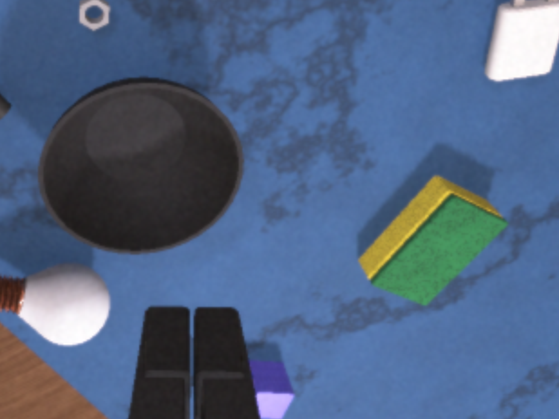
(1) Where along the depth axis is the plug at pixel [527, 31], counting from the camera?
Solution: 41 cm
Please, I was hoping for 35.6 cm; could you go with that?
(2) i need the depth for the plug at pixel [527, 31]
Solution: 41 cm
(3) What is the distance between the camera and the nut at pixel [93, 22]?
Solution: 33.2 cm
